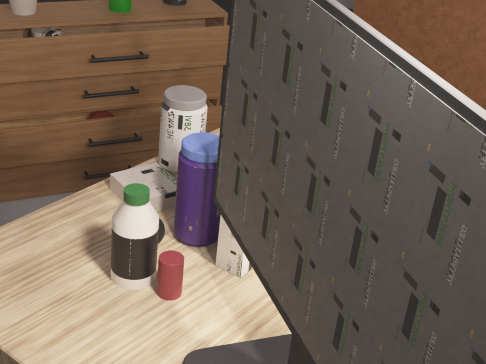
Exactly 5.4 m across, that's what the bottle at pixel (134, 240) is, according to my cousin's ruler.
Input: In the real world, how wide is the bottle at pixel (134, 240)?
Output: 5.4 m can't be right. It looks like about 5.4 centimeters.
